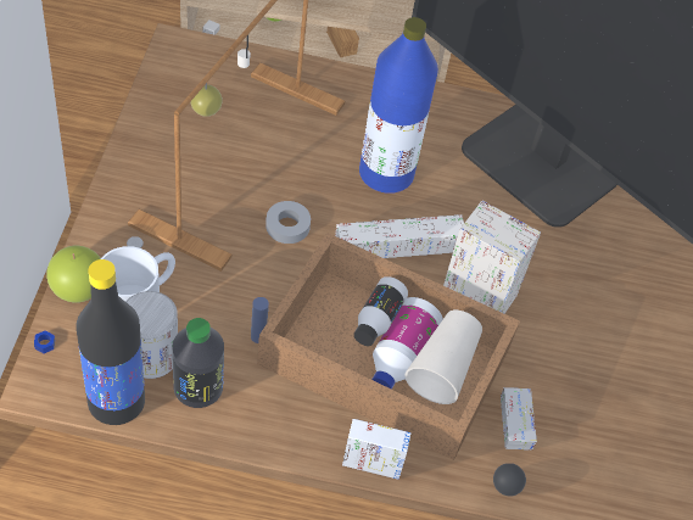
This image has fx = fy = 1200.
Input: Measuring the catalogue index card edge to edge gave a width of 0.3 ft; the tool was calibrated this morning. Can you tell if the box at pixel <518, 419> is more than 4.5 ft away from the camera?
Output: yes
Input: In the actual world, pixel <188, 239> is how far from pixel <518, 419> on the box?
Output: 1.8 ft
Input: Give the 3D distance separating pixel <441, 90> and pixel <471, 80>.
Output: 2.9 ft
